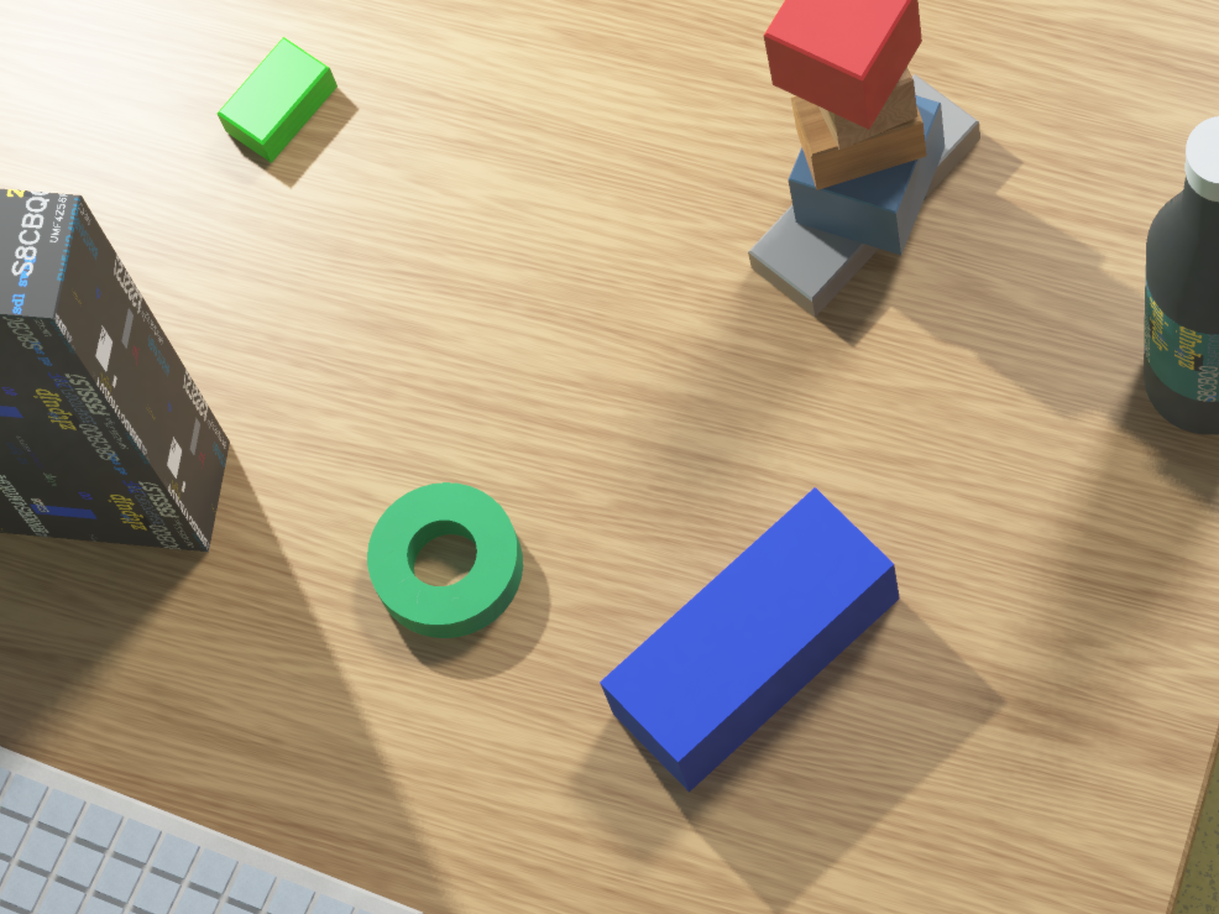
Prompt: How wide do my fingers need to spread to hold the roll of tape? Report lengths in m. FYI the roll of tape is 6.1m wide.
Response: That 6.1m doesn't fit this picture. I'd estimate 0.07m.

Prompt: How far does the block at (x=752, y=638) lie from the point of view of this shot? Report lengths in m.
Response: 1.6m

